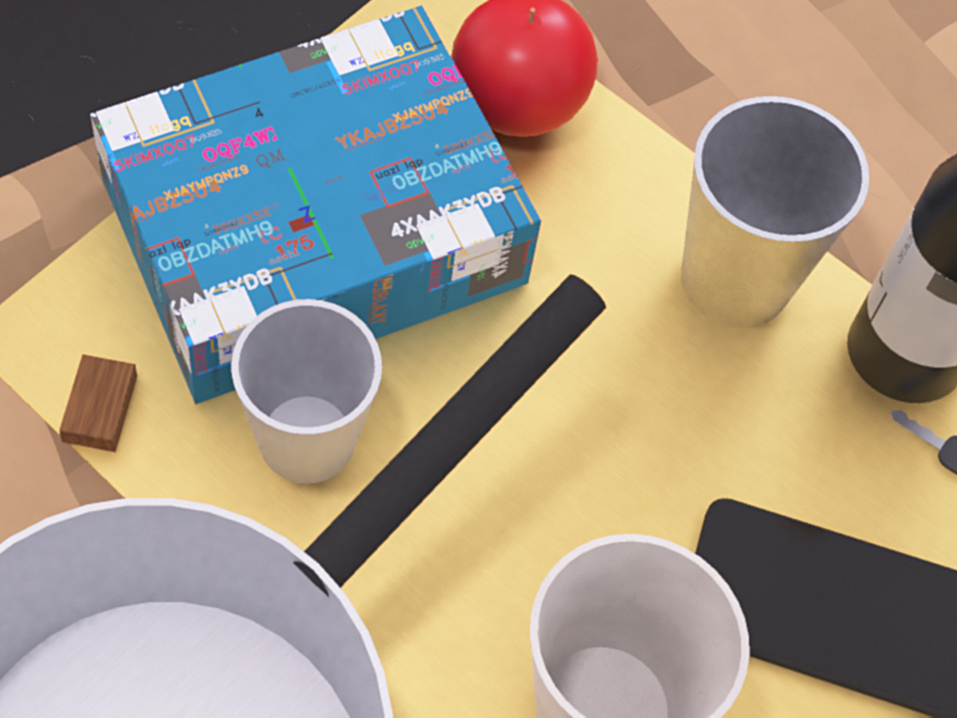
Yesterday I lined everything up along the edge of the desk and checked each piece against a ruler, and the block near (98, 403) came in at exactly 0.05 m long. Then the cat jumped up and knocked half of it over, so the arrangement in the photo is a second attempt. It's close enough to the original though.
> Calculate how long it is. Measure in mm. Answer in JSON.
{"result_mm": 50}
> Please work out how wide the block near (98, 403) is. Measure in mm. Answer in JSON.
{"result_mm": 32}
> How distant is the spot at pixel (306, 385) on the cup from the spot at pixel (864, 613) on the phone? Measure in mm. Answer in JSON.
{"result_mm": 306}
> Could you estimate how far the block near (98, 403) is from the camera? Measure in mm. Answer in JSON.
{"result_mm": 973}
